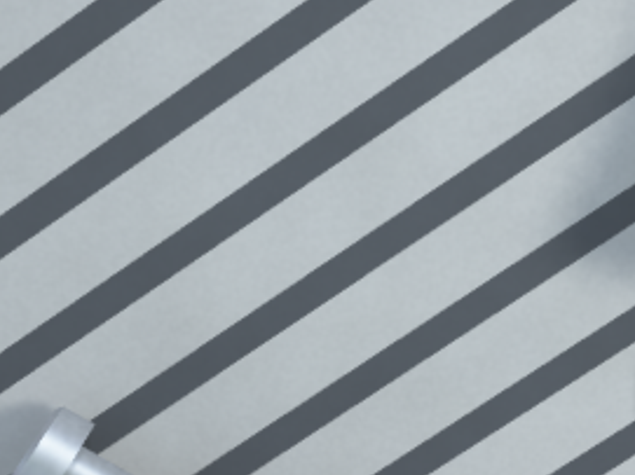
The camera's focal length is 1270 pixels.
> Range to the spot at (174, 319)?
14.7cm
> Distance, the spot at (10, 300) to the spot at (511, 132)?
5.9cm
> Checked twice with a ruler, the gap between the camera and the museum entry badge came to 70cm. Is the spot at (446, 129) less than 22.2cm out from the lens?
yes
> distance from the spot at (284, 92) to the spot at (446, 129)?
1.8cm
